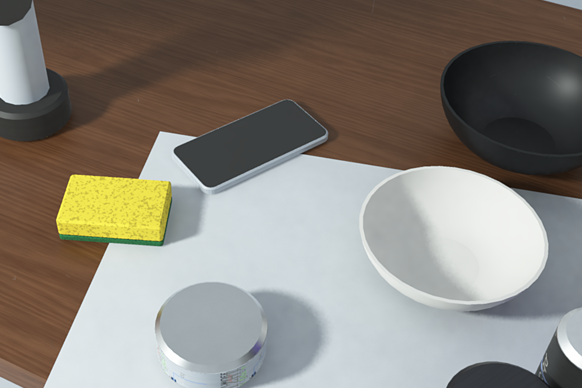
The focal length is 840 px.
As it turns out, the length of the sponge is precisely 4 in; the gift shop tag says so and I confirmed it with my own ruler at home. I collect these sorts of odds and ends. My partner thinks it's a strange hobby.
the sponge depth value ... 31 in
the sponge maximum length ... 4 in
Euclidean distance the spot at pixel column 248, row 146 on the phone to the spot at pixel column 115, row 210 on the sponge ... 7 in
